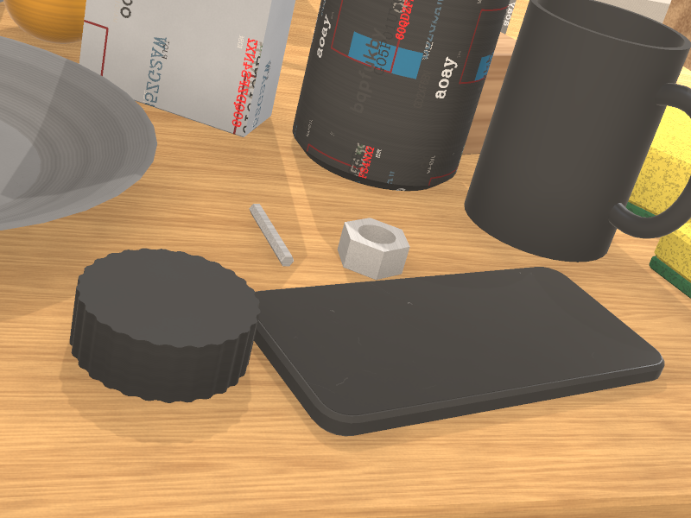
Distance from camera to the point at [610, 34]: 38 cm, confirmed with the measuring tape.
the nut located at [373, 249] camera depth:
31.5 cm
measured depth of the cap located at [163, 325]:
24 cm
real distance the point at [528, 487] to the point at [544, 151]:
14.1 cm
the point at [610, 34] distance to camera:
38 cm
